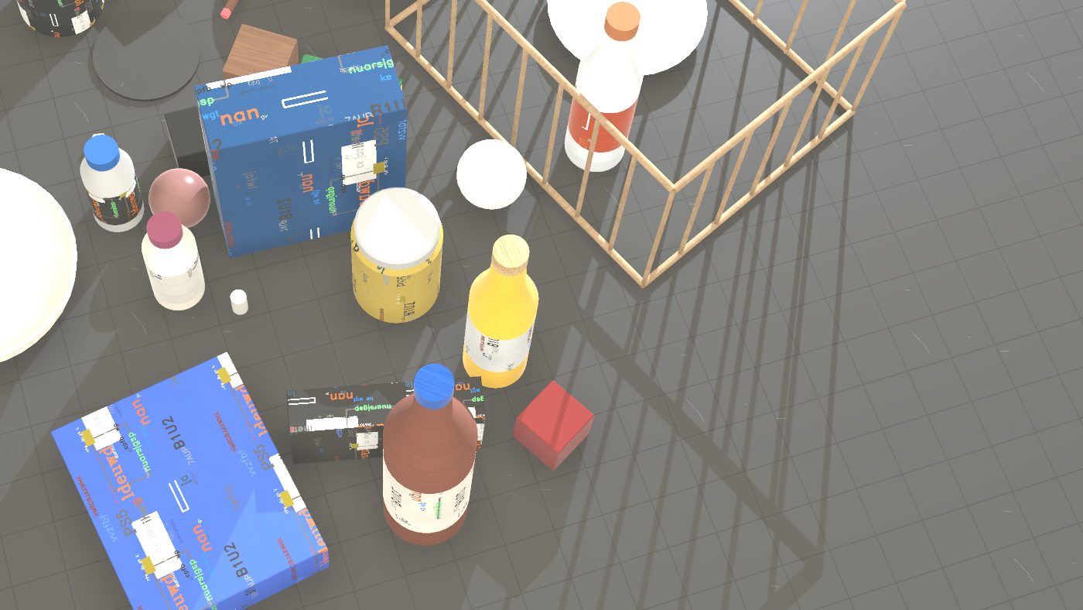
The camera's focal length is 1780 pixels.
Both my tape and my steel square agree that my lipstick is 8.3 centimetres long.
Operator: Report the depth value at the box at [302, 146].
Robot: 153 centimetres
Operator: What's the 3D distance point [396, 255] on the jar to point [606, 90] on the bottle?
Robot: 25 centimetres
